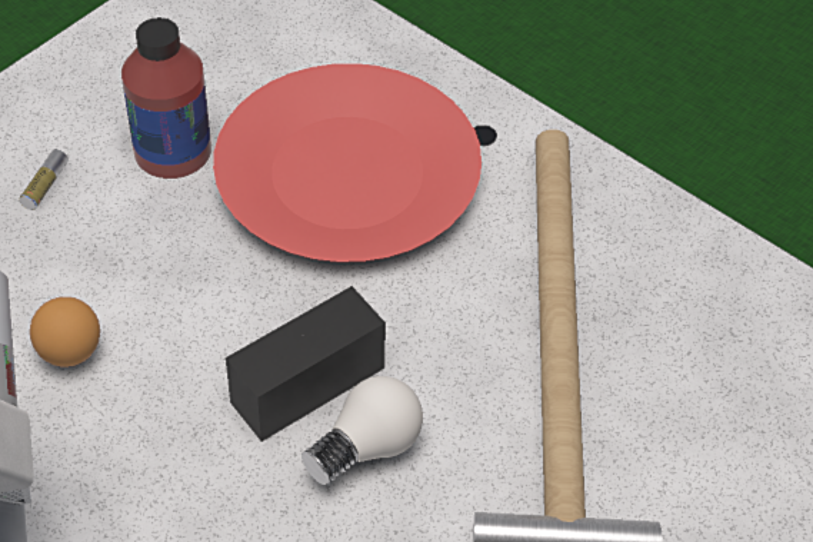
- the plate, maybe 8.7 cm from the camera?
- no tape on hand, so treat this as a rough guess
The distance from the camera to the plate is 113.7 cm.
